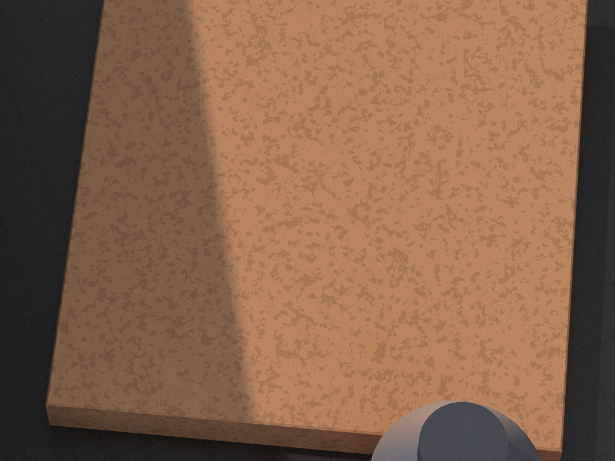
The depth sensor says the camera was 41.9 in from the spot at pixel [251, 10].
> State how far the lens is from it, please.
41.9 in
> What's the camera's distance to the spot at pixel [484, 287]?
40 in
